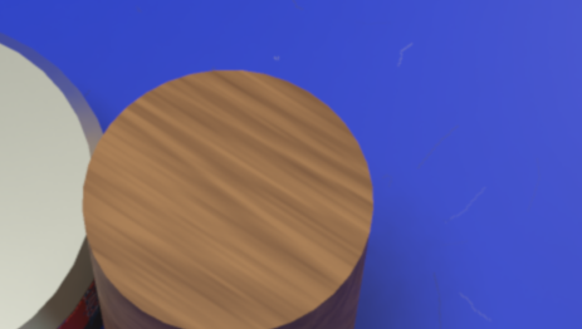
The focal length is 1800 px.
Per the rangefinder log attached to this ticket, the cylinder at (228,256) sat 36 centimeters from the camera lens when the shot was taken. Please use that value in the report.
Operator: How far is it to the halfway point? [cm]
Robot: 18 centimeters
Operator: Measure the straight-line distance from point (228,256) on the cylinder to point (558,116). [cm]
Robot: 14.7 centimeters
